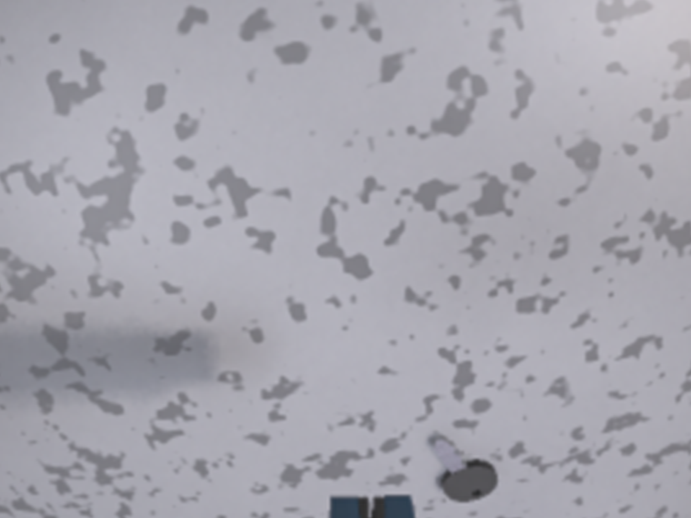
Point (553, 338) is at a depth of 18.9 cm.
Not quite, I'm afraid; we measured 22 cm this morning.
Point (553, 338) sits 22 cm from the camera.
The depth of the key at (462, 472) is 25 cm.
